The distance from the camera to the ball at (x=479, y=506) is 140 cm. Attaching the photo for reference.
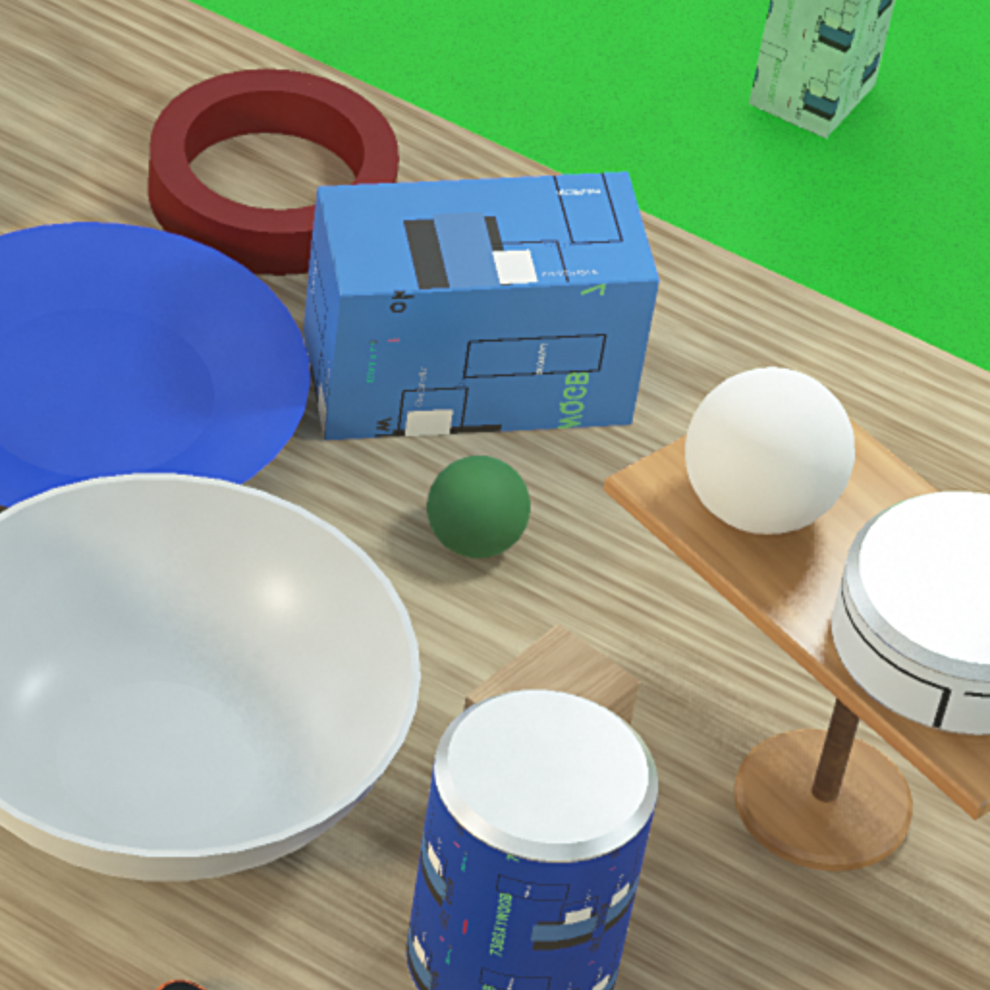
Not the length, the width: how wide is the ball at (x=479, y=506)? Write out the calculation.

Distance ≈ 140.0 cm (as stated)
Edge pixels: (427, 506), (529, 506)
Apparent size = 529 − 427 = 102 px
Focal length ≈ 3780 px
True size = distance × apparent size ÷ focal length = 140.0 × 102 ÷ 3780 = 3.8 cm
